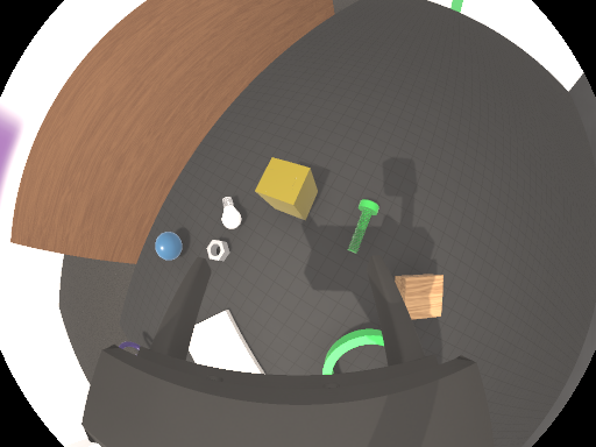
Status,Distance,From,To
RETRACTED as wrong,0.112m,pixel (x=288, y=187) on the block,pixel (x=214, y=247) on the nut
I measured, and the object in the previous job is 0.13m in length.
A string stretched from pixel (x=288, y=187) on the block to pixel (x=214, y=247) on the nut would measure 0.139m.
